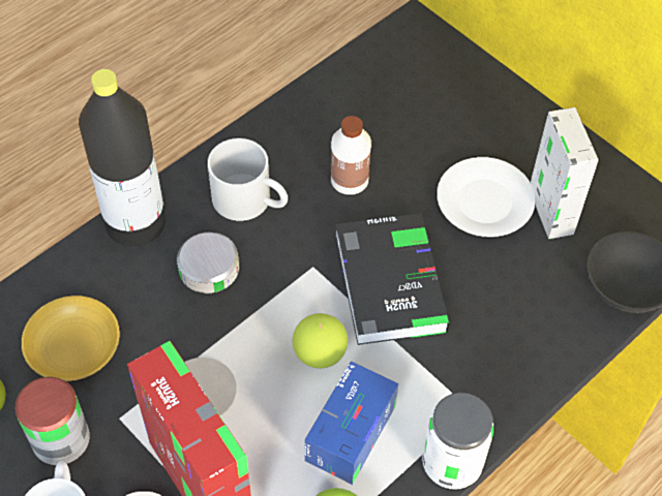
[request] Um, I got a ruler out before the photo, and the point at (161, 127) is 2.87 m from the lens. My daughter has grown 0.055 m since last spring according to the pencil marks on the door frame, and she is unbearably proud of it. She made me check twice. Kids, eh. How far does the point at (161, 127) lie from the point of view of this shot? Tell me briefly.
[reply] Depth: 2.87 m.
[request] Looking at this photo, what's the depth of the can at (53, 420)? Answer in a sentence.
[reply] The camera is 1.4 m from the can at (53, 420).
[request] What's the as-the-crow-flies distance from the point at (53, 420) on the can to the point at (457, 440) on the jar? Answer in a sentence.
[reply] It comes to 0.48 m.
